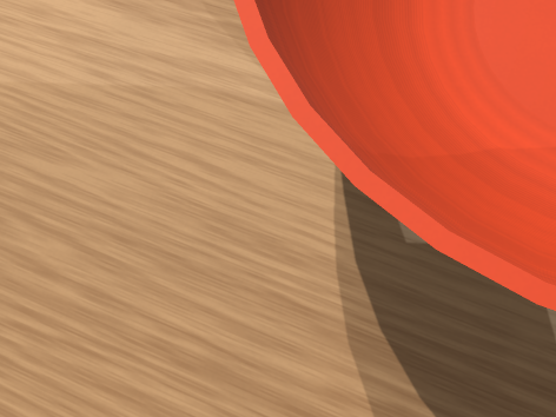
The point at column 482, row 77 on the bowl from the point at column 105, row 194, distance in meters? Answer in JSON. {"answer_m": 0.083}
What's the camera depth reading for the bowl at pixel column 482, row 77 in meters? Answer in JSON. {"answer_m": 0.142}
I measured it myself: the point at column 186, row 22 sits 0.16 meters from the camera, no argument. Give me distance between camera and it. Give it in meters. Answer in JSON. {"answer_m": 0.16}
